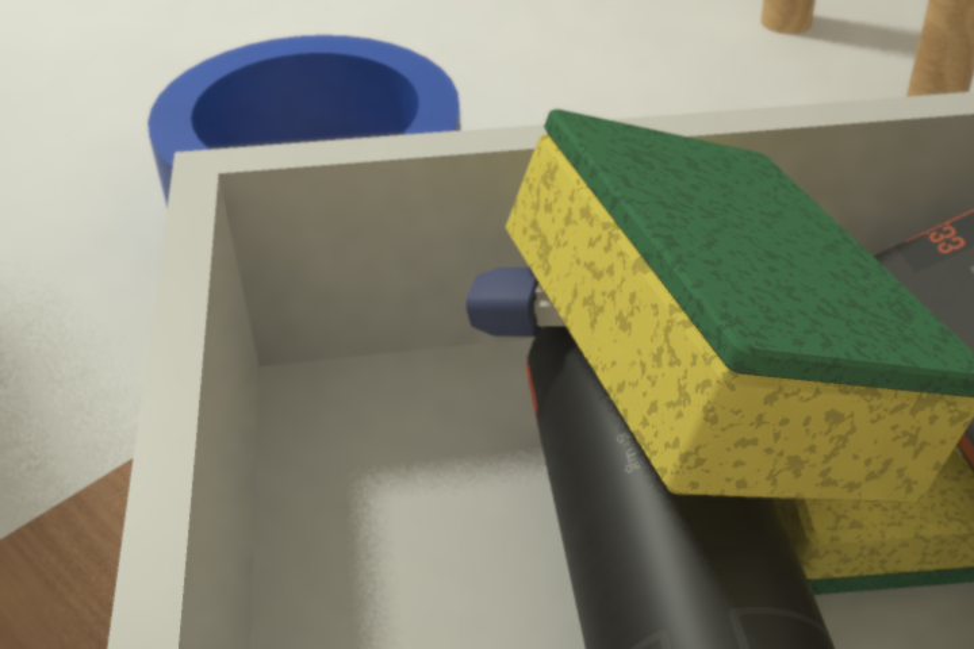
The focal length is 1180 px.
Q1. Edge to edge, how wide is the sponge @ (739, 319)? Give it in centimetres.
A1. Around 12.4 cm.

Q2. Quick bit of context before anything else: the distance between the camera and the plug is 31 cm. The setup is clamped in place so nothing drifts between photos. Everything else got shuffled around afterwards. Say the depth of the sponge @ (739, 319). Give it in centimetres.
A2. Around 23.1 cm.

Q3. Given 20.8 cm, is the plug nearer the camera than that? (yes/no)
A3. No.

